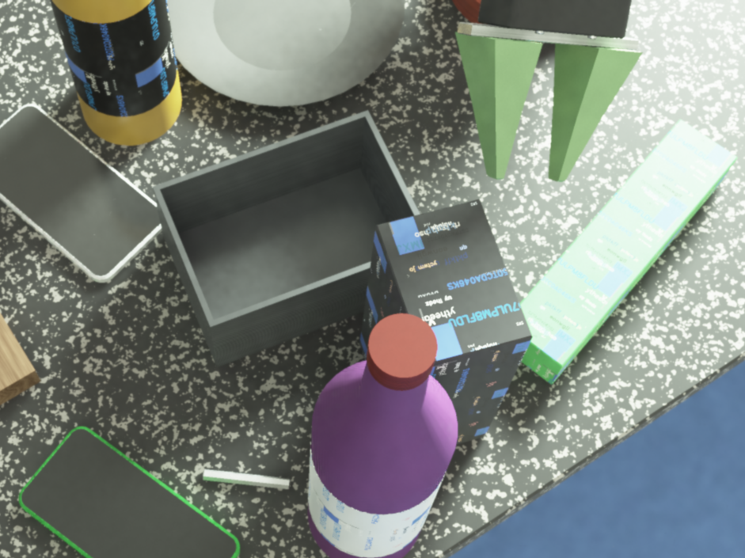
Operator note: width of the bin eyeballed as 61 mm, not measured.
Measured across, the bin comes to 163 mm.
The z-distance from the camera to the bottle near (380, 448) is 602 mm.
